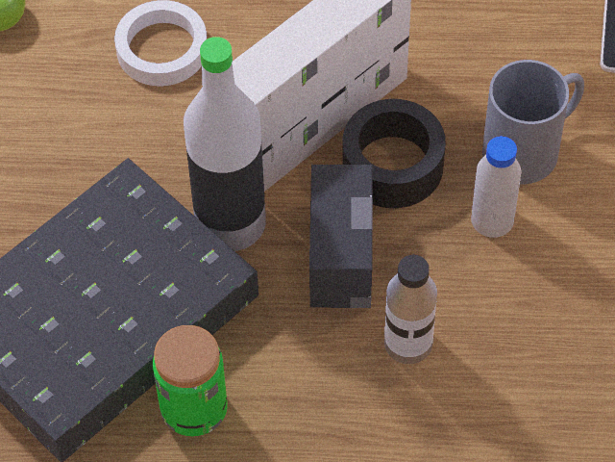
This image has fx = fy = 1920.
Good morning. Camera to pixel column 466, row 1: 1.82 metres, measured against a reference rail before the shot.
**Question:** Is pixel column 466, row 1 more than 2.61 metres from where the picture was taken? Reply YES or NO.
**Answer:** NO

